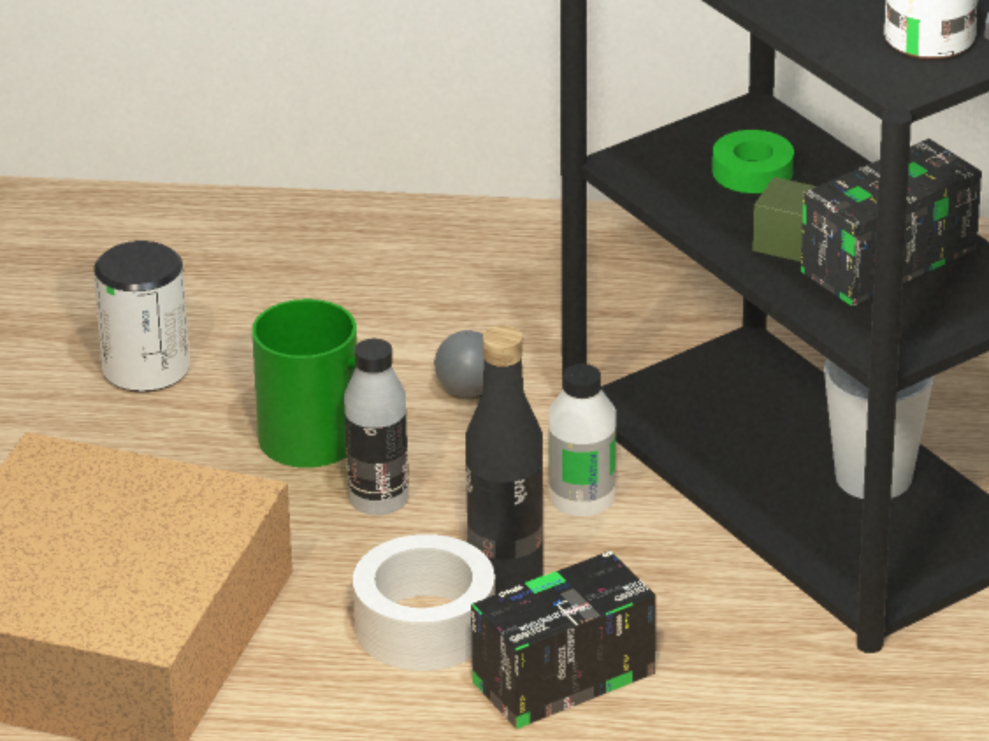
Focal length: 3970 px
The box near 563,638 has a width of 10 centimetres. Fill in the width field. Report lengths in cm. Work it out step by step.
Actual size = 10.0 cm (as stated)
So the width is 10.0 cm.
